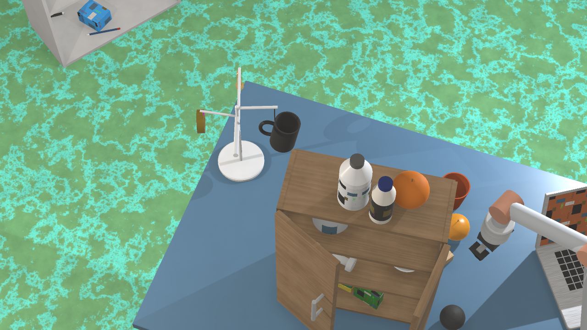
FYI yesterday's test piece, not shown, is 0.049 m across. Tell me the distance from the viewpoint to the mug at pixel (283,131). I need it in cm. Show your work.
Physical span ≈ 9.8 cm
Edge pixels: (269, 141), (299, 118)
Span in the image = √((299 - 269)² + (141 - 118)²) = 38 px
Focal length ≈ 1030 px
Distance from the camera = focal length · physical span / span in the image = 1030 · 9.8 / 38 = 265.6 cm
